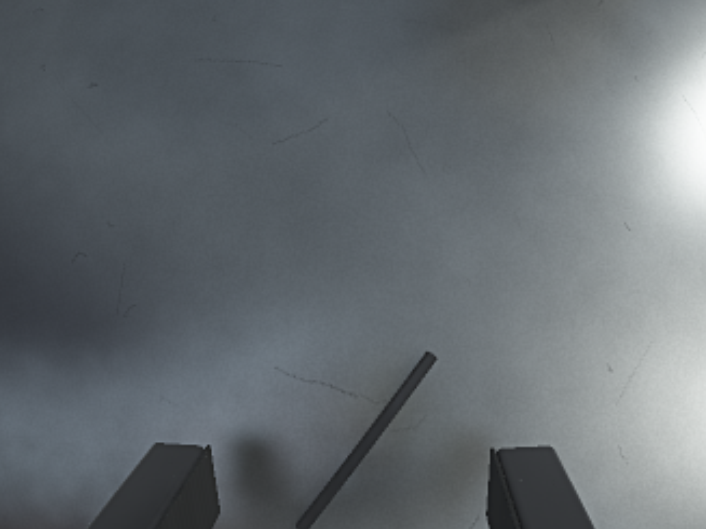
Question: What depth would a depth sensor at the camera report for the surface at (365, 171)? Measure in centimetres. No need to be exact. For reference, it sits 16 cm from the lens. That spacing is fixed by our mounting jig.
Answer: 16 cm

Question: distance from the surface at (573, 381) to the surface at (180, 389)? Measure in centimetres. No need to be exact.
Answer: About 10 cm

